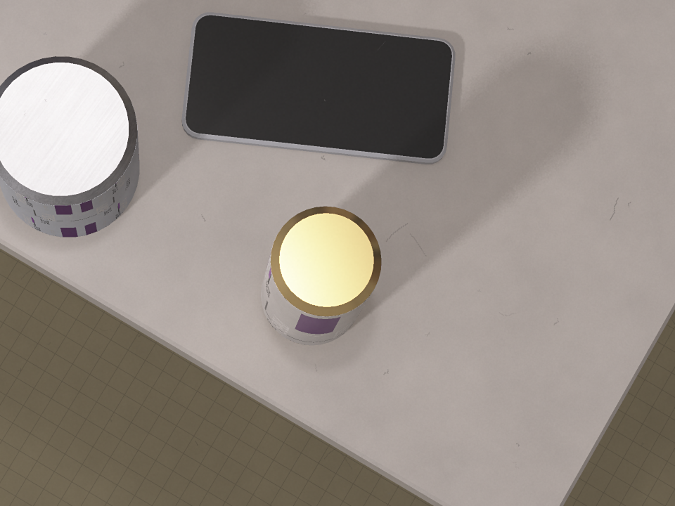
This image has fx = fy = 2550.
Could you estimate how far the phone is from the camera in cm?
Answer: 135 centimeters
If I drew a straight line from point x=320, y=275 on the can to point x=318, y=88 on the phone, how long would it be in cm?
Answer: 17 centimeters
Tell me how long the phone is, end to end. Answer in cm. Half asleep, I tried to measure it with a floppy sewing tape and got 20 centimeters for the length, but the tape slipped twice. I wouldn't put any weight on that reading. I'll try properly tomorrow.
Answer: 14 centimeters
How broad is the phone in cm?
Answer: 7 centimeters
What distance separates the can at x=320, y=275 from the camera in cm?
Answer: 121 centimeters
